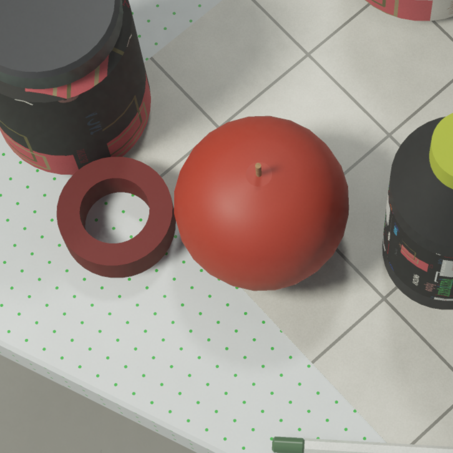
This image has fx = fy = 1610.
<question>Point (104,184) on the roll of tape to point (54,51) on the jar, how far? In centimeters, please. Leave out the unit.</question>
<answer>10</answer>
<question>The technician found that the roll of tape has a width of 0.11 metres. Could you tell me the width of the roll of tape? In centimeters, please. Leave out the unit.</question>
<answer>11</answer>
